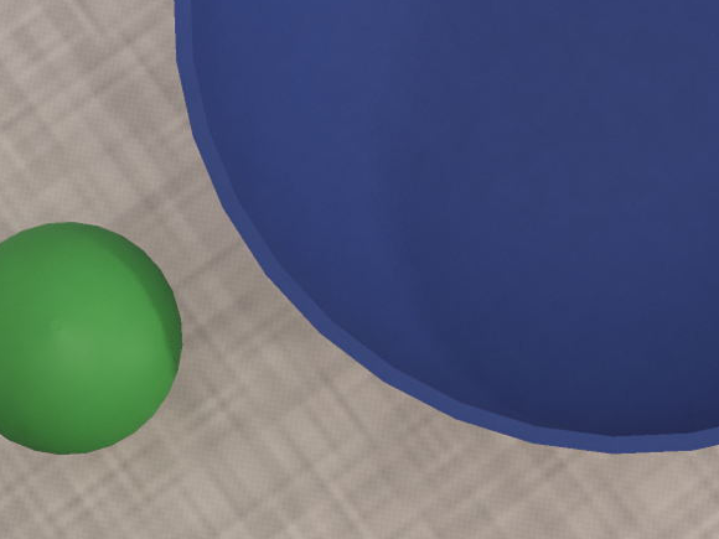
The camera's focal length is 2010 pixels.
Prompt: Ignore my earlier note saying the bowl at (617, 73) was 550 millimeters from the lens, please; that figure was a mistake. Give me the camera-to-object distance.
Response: 400 millimeters

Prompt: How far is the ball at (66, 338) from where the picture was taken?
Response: 348 millimeters

